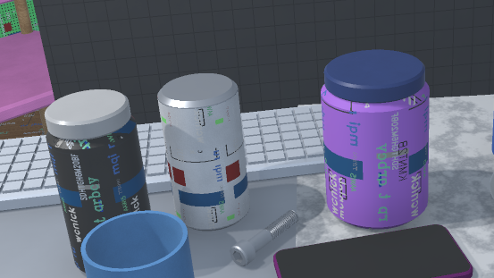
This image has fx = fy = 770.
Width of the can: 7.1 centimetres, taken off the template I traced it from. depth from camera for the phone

65.7 centimetres

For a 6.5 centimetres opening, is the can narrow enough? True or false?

False

